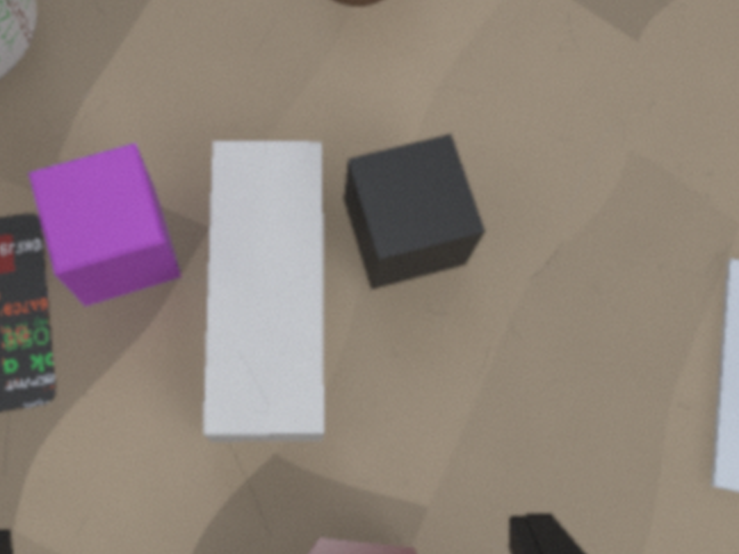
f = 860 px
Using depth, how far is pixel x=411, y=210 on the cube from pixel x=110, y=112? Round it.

10 centimetres

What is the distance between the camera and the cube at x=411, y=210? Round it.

22 centimetres

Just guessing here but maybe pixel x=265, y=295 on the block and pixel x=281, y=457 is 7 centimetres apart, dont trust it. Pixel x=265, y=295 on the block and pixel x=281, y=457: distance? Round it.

4 centimetres

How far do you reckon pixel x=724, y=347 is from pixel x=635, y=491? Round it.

5 centimetres

